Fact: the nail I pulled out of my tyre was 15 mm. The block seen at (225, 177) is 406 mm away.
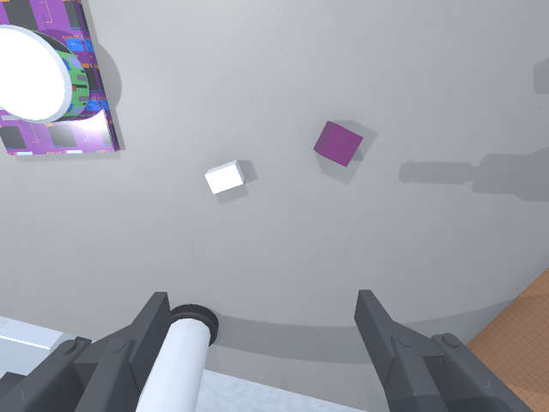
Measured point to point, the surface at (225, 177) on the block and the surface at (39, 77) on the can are 259 mm apart.
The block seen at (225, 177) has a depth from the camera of 406 mm.
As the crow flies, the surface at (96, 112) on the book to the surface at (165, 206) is 174 mm.
